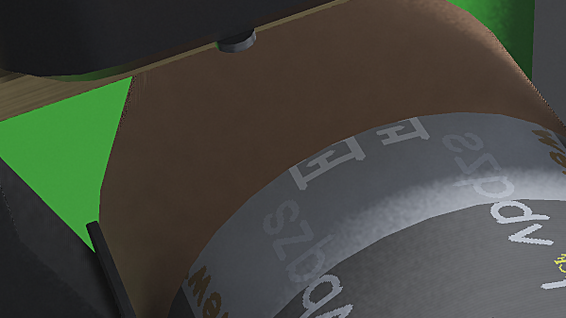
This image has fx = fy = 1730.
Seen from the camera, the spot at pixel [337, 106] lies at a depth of 24.6 cm.
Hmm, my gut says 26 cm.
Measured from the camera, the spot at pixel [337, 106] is 24.6 cm away.
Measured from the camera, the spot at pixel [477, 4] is 71.2 cm away.
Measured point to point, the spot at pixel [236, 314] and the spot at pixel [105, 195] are 5.1 cm apart.
